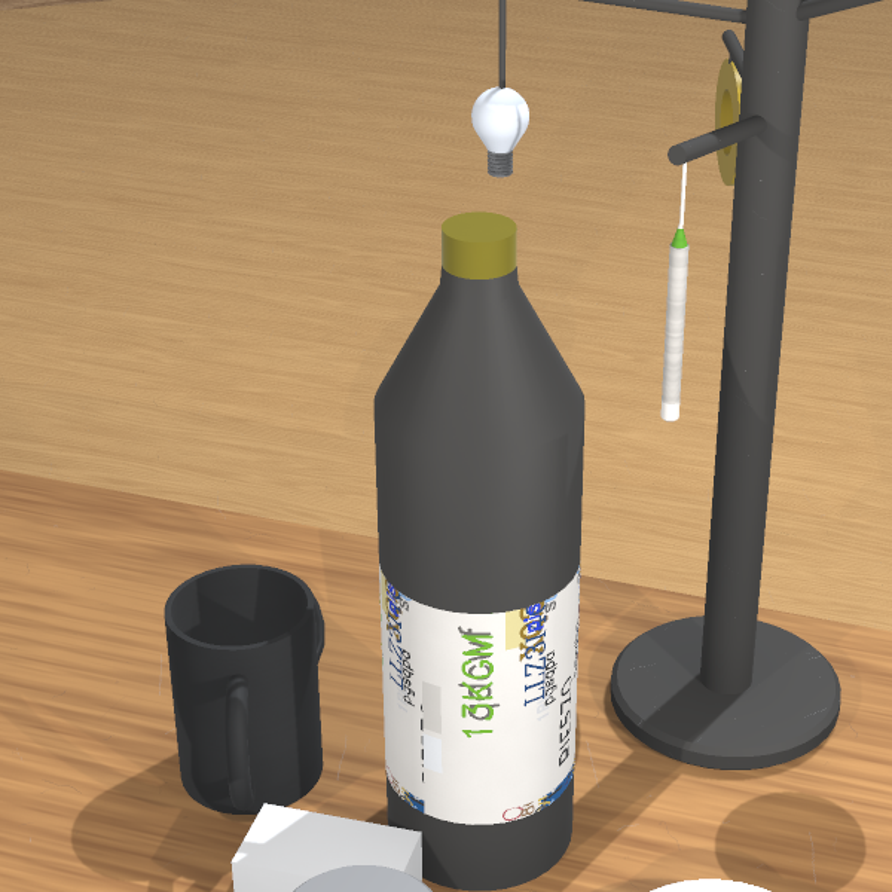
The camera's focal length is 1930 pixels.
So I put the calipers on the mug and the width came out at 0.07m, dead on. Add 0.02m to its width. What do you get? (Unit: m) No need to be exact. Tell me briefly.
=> It works out to 0.09m.
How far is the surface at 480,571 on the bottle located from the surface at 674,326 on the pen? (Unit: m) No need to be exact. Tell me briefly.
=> Straight line: 0.14m.
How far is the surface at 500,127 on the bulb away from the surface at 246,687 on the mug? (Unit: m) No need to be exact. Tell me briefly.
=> Straight line: 0.29m.
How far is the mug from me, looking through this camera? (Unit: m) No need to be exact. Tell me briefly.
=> 0.91m.
